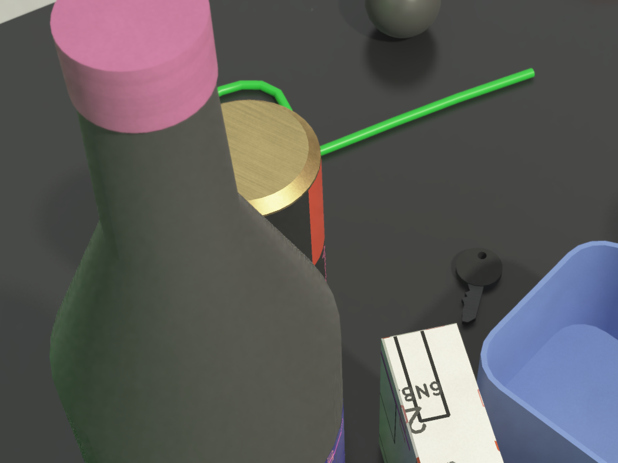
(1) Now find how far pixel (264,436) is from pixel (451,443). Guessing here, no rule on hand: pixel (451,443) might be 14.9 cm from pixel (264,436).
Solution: Roughly 13 cm.
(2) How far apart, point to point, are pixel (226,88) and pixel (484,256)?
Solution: Roughly 15.8 cm.
